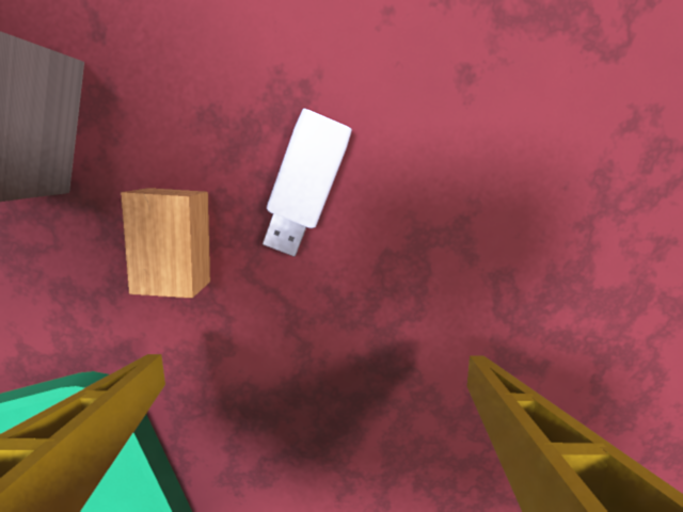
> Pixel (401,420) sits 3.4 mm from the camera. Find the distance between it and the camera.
It looks closer to 158 mm, so I'd double-check that 3.4 mm.
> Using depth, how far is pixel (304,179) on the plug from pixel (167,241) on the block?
48 mm
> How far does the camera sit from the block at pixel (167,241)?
123 mm
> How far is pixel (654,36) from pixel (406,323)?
124 mm
